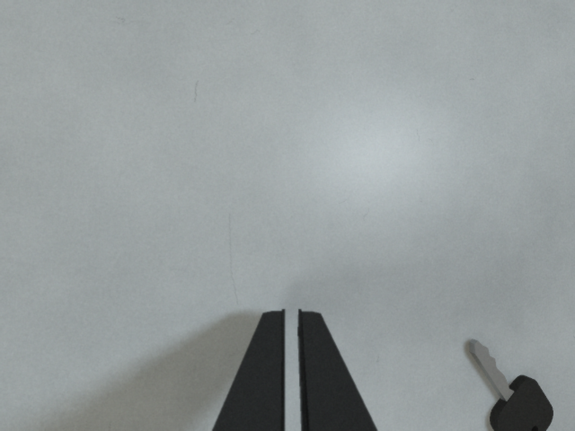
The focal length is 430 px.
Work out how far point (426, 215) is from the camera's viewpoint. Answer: 15.4 cm, roughly.
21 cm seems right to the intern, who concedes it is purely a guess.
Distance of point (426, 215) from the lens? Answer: I'd say 15.4 cm.
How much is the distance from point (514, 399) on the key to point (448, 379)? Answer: Approximately 3.2 cm.
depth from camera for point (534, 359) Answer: About 17.7 cm from the camera.
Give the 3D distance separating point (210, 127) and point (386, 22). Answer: approx 7.2 cm
